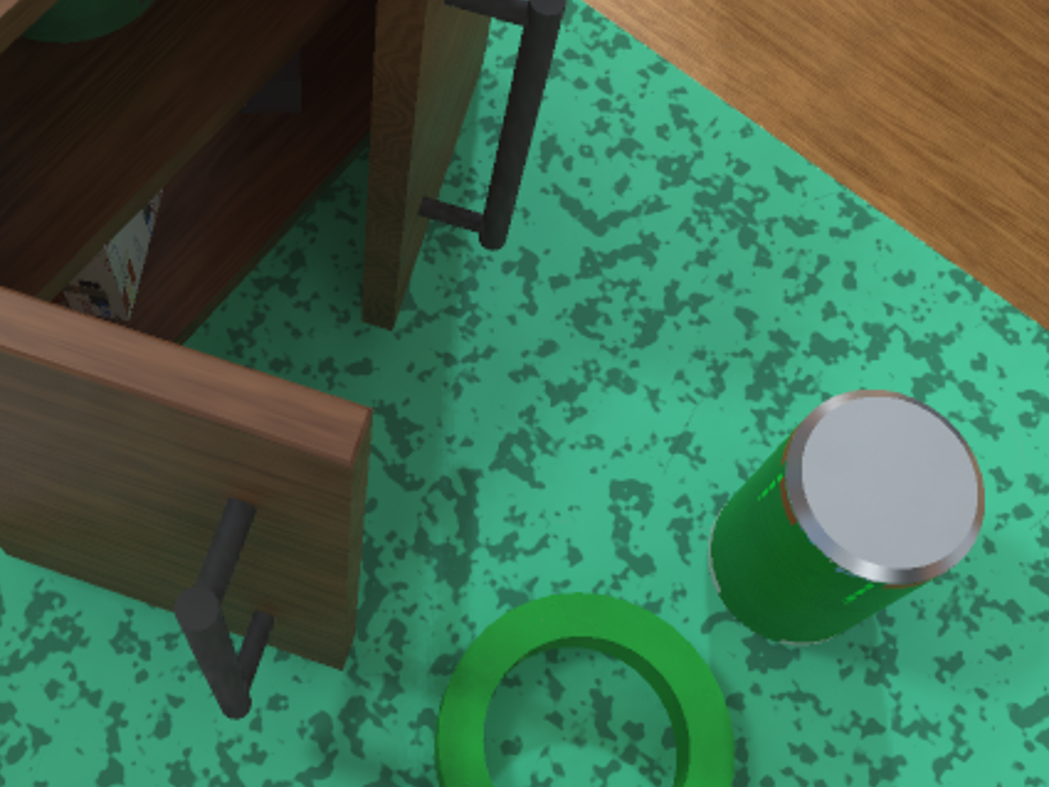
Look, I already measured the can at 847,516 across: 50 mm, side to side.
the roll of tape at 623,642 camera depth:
464 mm
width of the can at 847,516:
50 mm
